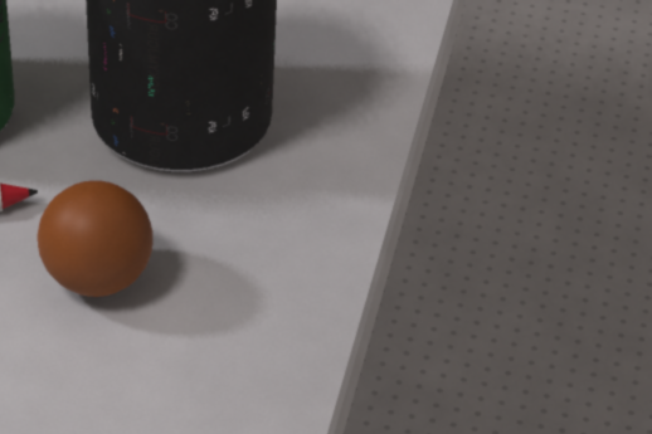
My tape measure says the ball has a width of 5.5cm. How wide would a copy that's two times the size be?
11cm.
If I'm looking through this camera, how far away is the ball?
~87.7cm.
